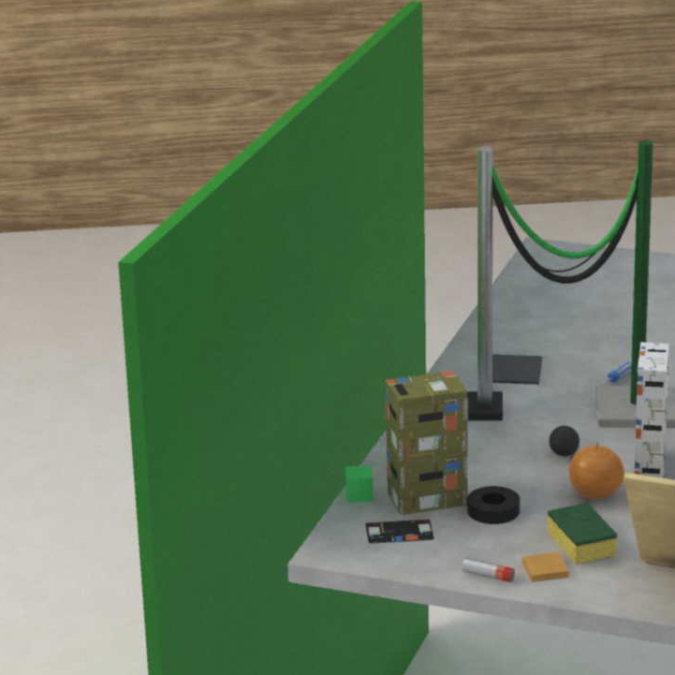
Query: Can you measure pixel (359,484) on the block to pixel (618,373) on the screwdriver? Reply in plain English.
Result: The vector from pixel (359,484) on the block to pixel (618,373) on the screwdriver has a length of 0.52 m.
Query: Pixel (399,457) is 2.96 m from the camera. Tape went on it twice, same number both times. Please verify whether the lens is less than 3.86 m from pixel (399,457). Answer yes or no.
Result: yes
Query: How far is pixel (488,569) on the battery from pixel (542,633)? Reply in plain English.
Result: Taking depth into account, pixel (488,569) on the battery and pixel (542,633) are 1.47 m apart.
